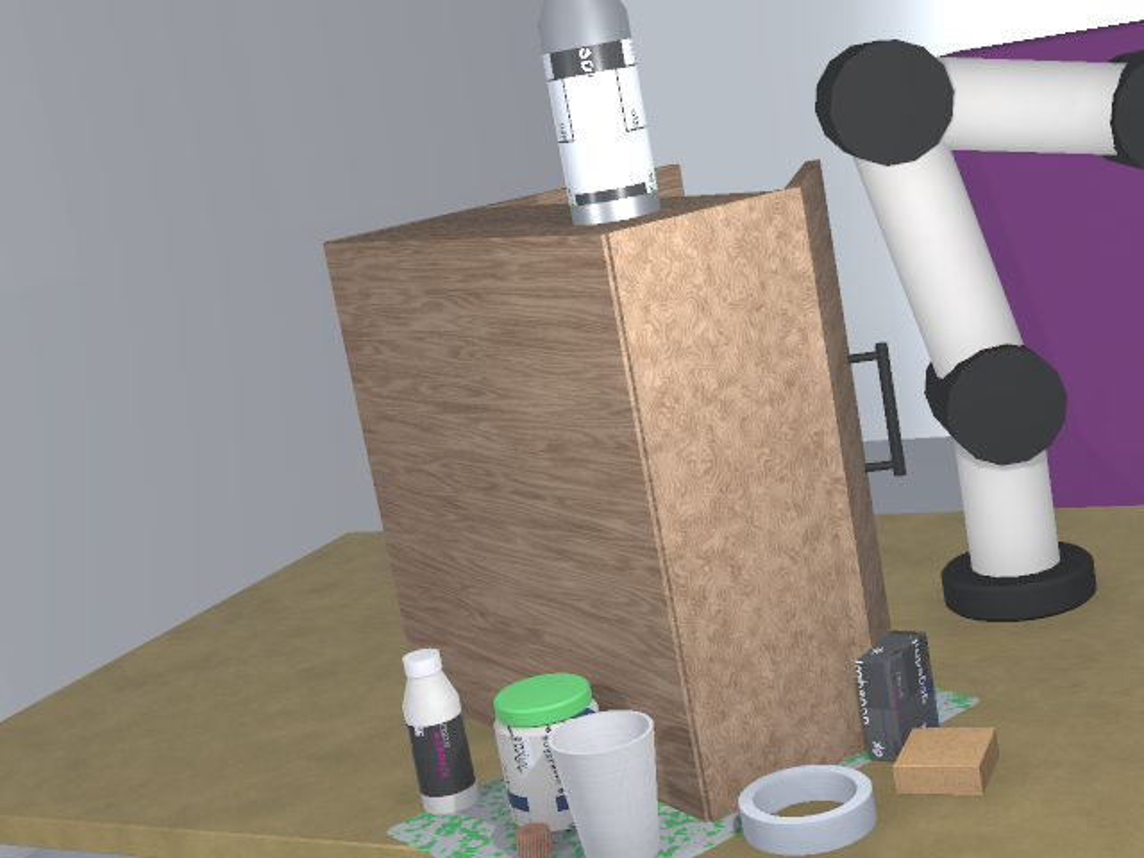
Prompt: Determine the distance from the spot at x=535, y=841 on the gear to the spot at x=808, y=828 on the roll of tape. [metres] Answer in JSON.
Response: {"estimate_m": 0.21}

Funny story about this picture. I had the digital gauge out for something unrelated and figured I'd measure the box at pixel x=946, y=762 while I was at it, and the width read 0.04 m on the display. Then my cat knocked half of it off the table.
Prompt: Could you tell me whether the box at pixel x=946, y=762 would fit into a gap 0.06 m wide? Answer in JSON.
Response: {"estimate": true}

